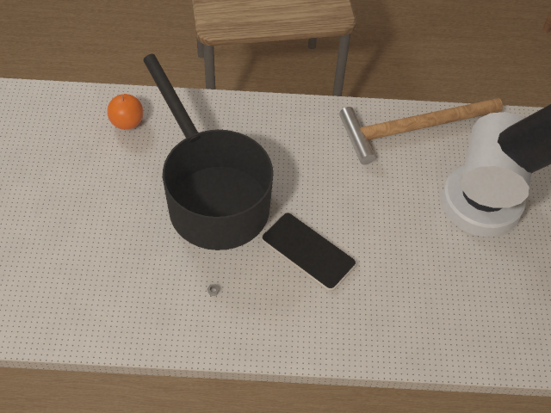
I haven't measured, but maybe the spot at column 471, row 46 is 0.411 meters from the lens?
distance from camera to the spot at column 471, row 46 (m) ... 2.842
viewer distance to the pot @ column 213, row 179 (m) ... 1.358
